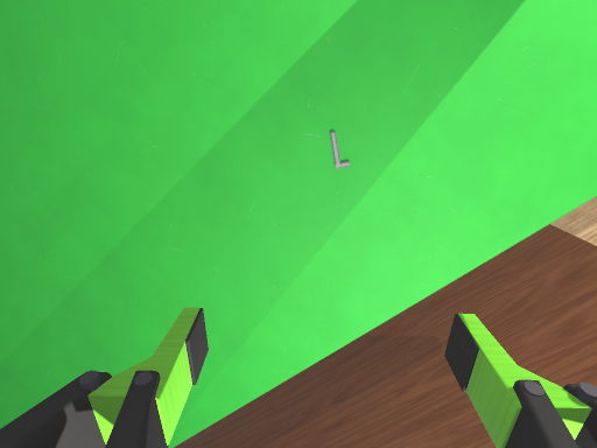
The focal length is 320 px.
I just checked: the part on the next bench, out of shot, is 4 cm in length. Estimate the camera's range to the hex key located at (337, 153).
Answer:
35.9 cm.
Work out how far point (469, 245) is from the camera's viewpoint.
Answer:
37.5 cm.
